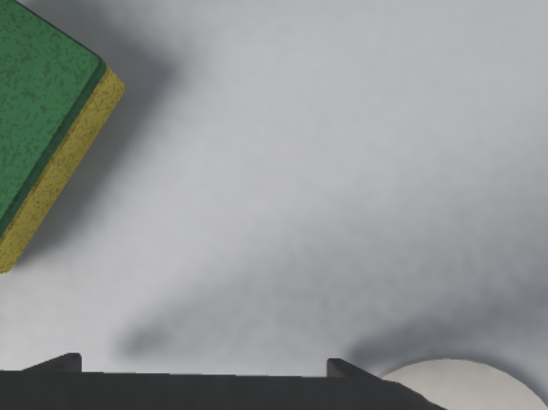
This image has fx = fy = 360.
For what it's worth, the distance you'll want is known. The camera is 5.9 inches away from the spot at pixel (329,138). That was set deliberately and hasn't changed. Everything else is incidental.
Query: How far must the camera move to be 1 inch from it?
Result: 4.9 inches.
